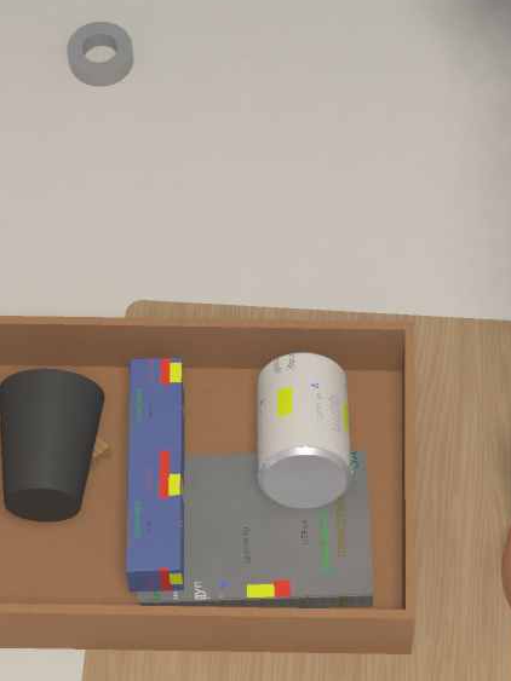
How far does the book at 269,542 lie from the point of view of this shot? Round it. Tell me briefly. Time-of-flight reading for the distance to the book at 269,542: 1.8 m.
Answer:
The camera sees the book at 269,542 at a depth of 1.8 m.
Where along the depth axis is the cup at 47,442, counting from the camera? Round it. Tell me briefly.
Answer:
Measured from the camera, the cup at 47,442 is 1.8 m away.
